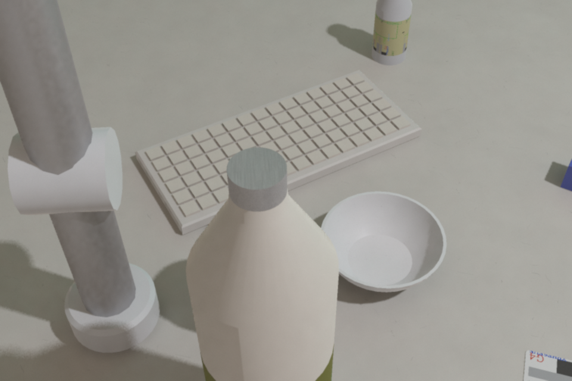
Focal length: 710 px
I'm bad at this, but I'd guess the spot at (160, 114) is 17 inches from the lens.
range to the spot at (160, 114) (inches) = 33.9
